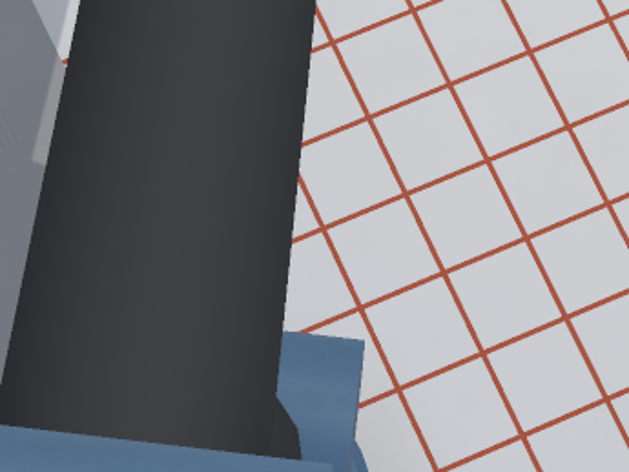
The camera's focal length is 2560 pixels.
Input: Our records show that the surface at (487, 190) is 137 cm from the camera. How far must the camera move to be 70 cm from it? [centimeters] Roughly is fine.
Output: 67 cm
